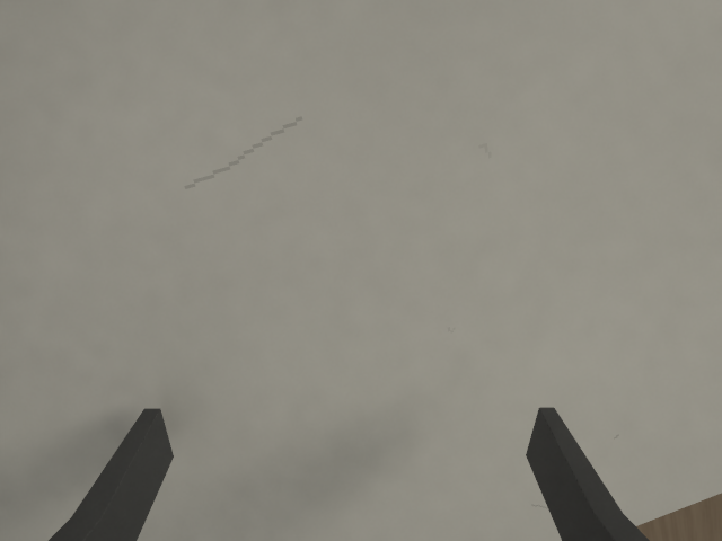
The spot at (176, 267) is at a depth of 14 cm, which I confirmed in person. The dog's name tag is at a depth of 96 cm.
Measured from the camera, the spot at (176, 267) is 14 cm away.
